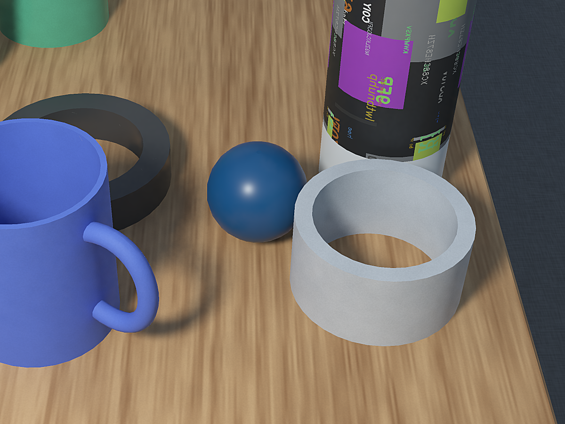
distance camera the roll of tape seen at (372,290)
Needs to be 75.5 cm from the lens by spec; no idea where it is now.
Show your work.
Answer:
Actual span: about 9.1 cm
Opposite edges: (292, 245), (469, 259)
Span in the image = sqrt((469 - 292)^2 + (259 - 245)^2) = 178 px
Focal length: about 1000 px
Depth = focal length * actual span / span in the image = 1000 * 9.1 / 178 = 51.1 cm
